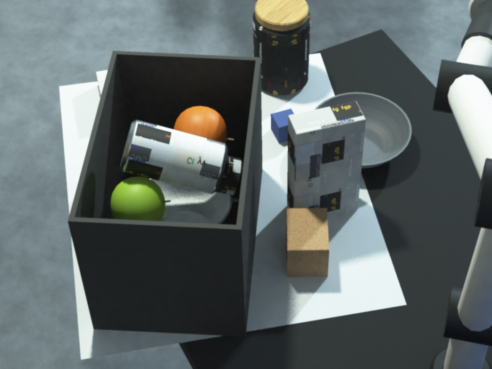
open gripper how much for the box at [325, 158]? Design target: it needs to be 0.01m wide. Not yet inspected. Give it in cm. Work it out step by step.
Distance from the camera ~ 138.6 cm
Opposite edges: (288, 157), (362, 158)
Span in the image = sqrt((362 - 288)**2 + (158 - 157)**2) = 74 px
Focal length ~ 1010 px
Physical span = distance from the camera * span in the image / focal length = 138.6 * 74 / 1010 = 10.2 cm
